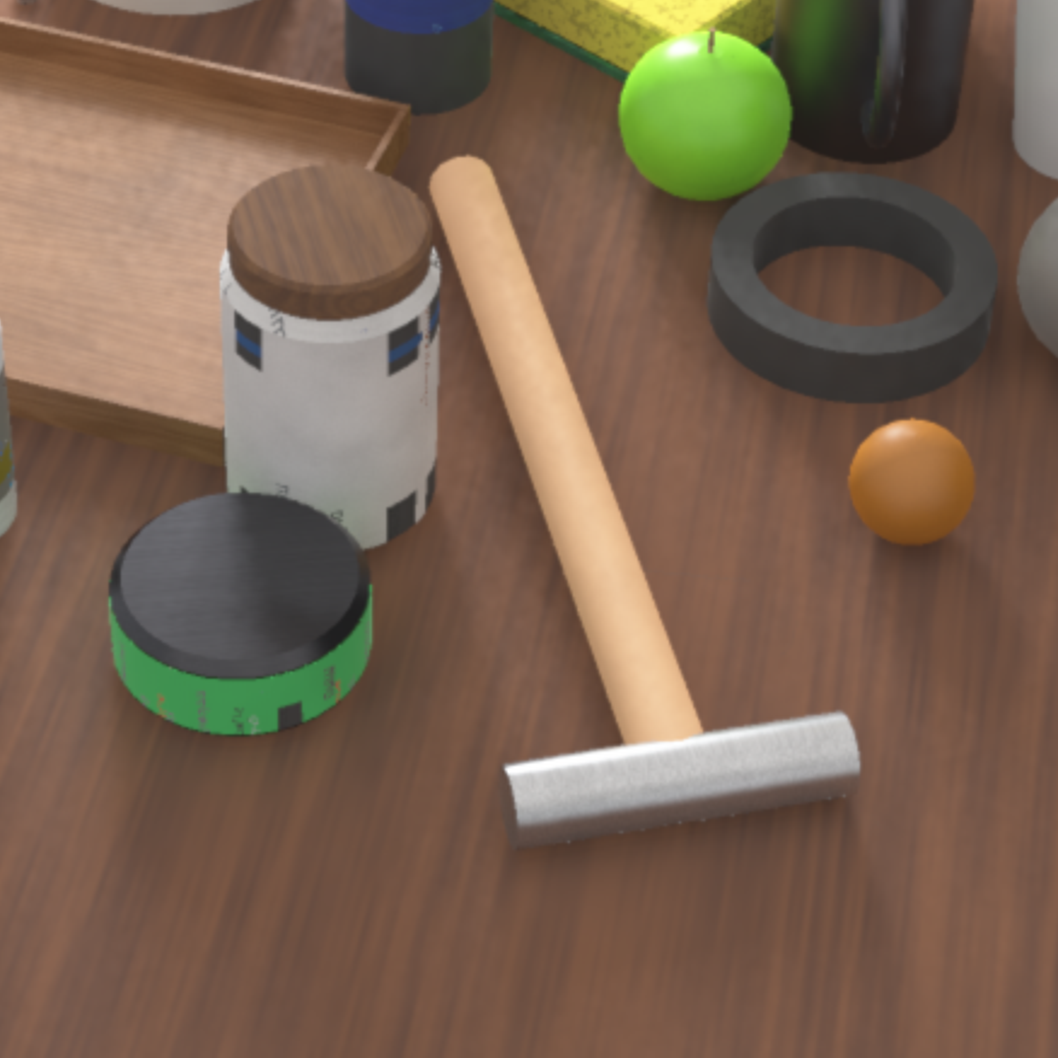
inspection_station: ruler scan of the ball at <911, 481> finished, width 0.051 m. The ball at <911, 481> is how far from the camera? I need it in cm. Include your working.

Actual size = 5.1 cm, as given
Edges: (851, 483), (974, 483)
Apparent size = 974 − 851 = 123 px
Focal length ≈ 3260 px
Distance from the camera = focal length × actual size ÷ apparent size = 3260 × 5.1 ÷ 123 = 135.2 cm
